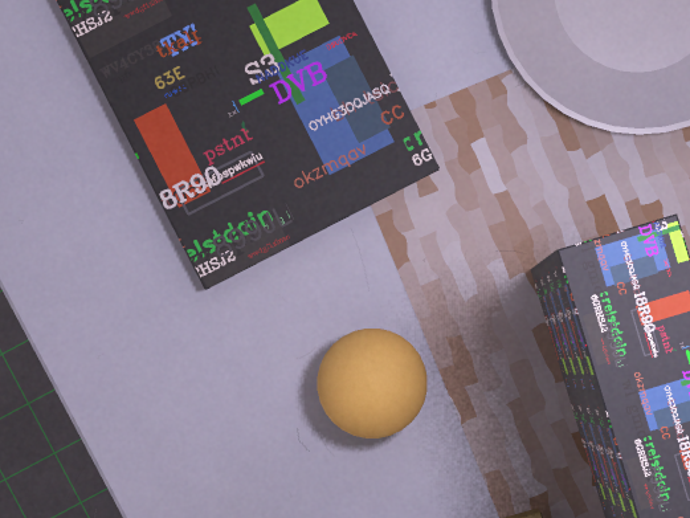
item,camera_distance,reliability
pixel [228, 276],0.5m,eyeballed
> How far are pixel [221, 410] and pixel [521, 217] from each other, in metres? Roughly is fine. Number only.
0.2
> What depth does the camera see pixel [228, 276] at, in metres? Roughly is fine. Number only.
1.6
